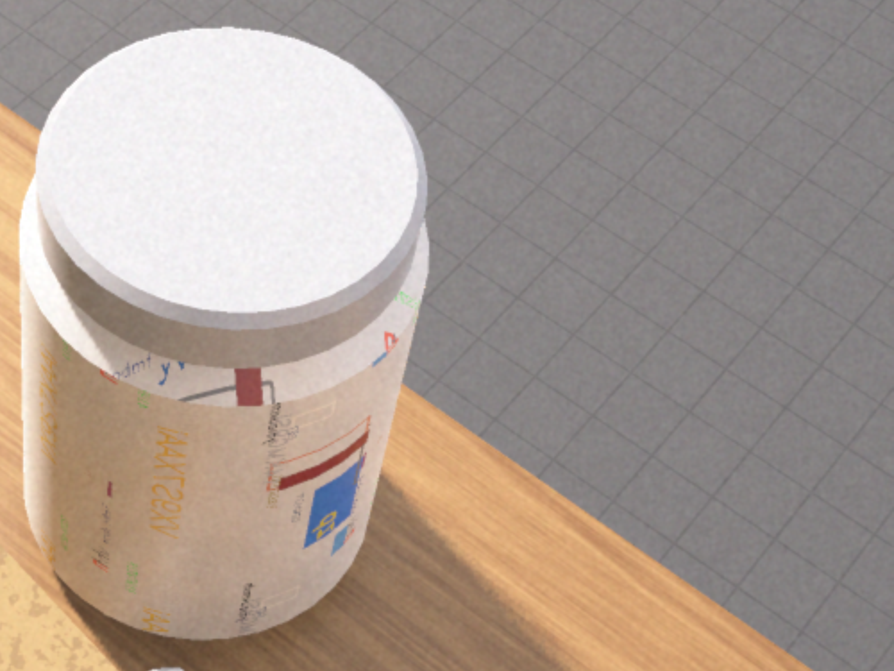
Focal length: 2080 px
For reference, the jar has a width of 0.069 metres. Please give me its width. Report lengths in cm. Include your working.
True span ≈ 6.9 cm (your figure)
No estimate is needed, so the answer is 6.9 cm.
